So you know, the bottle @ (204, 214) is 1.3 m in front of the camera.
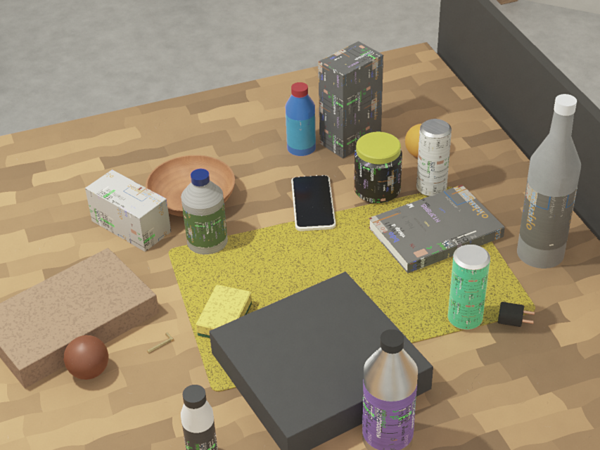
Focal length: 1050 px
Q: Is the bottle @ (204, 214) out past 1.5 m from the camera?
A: No
